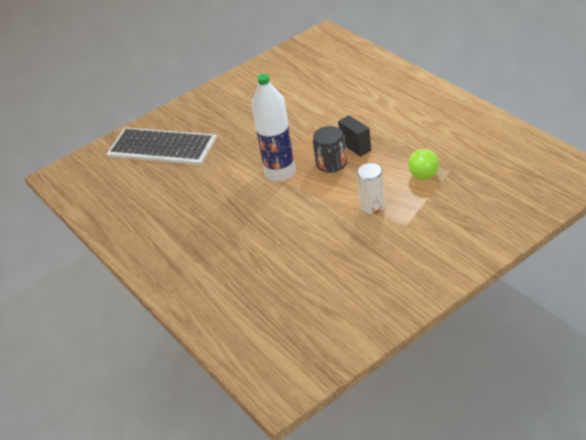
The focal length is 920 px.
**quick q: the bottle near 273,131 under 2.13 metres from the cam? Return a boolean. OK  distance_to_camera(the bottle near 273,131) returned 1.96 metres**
true

